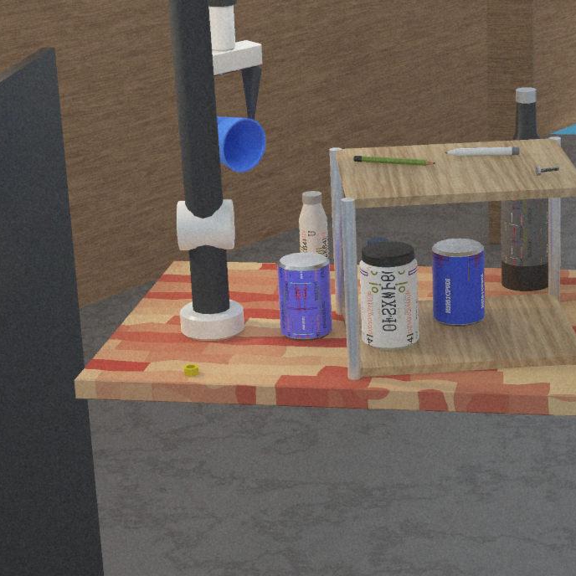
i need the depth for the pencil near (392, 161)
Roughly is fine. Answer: 2.5 m
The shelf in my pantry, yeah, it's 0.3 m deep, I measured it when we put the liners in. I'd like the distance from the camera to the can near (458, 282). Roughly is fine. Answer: 2.6 m
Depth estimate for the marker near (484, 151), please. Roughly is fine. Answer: 2.5 m
